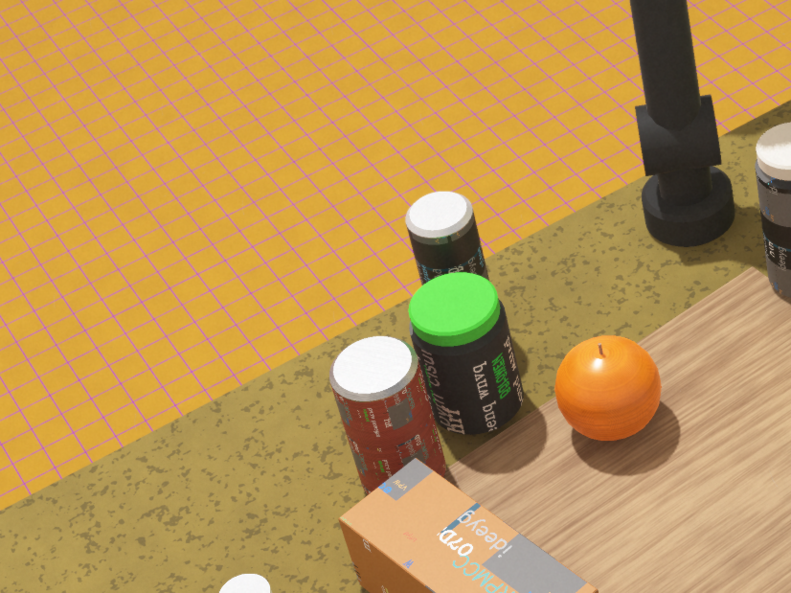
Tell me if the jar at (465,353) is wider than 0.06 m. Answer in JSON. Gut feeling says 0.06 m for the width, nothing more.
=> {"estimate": true}
